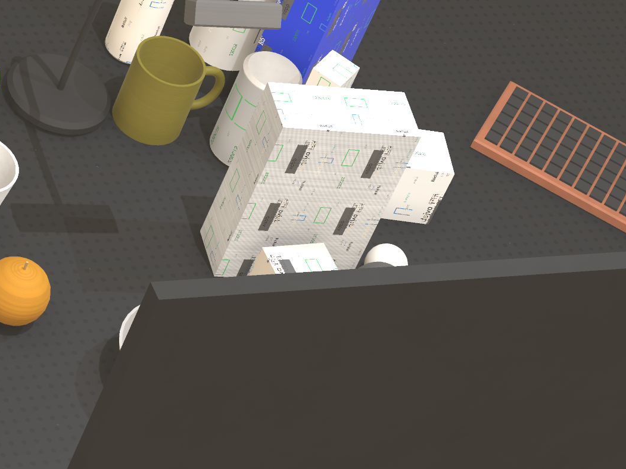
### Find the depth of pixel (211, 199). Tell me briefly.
Somewhere near 3.61 metres.

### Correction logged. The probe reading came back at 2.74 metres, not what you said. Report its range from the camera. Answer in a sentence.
That's 2.74 metres.

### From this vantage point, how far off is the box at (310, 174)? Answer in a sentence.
The depth is 2.62 metres.

